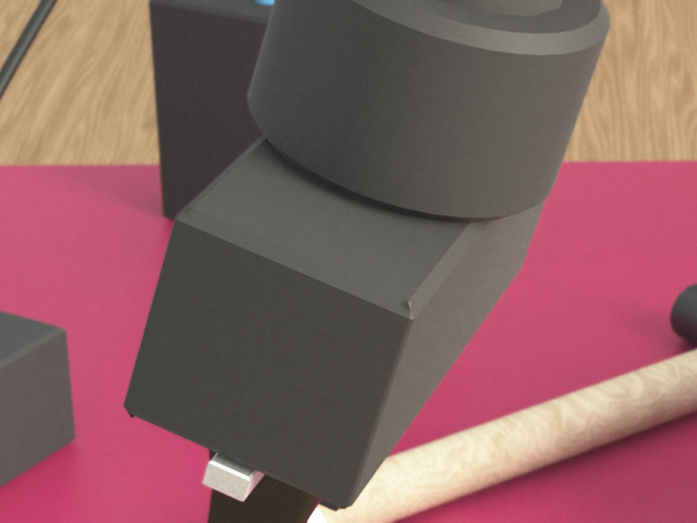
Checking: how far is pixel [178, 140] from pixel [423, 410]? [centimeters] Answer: ~25.1 cm
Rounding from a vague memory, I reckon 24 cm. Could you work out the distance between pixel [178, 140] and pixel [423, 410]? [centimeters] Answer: ~25.1 cm
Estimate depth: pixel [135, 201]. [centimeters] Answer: ~137.1 cm
